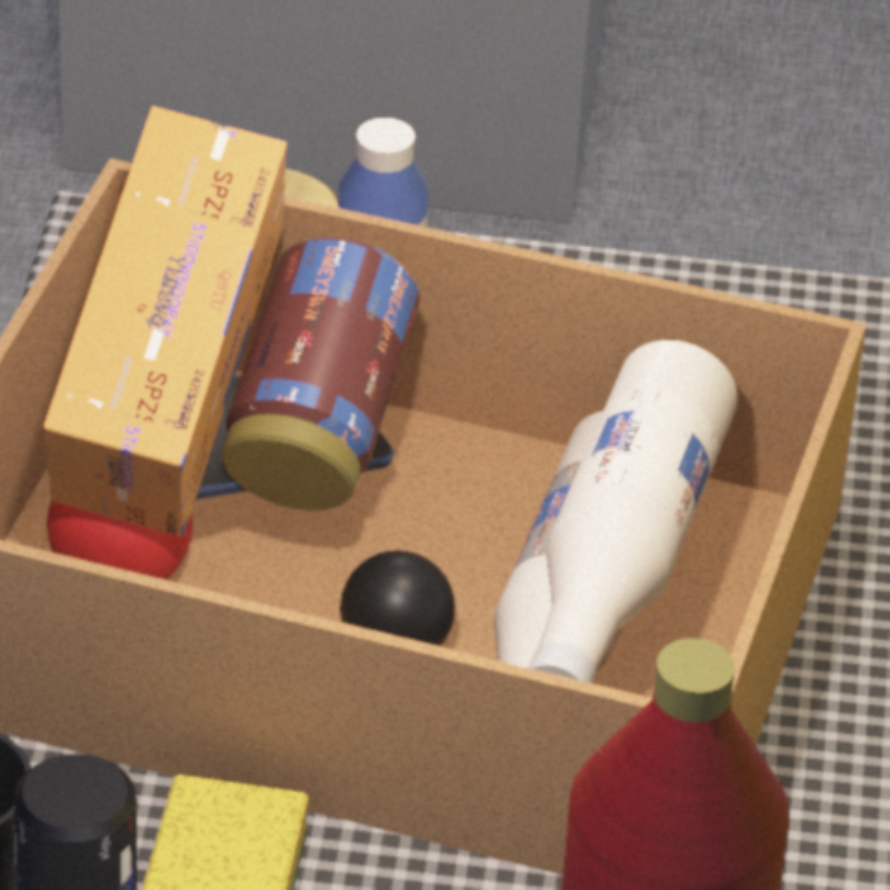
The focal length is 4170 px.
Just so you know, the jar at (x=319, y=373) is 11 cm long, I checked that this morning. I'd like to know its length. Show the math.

Actual size = 11.0 cm (your figure)
No estimate is needed, so the answer is 11.0 cm.
